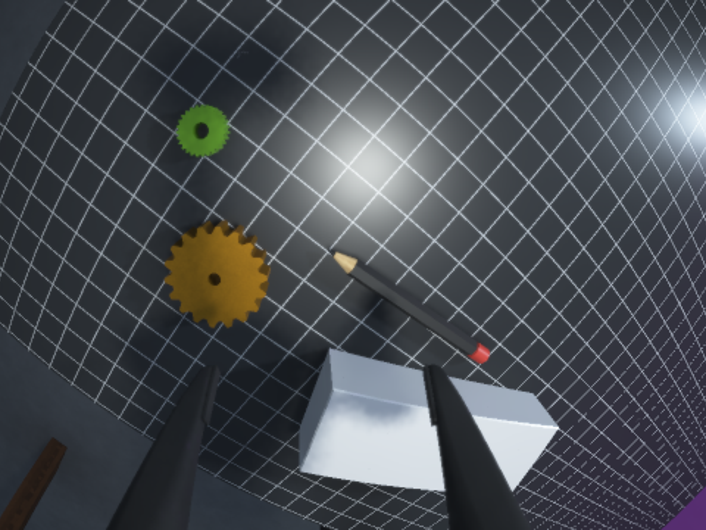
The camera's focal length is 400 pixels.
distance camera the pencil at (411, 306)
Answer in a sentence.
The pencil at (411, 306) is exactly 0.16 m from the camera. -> The distance from the camera to the pencil at (411, 306) is 0.16 m.
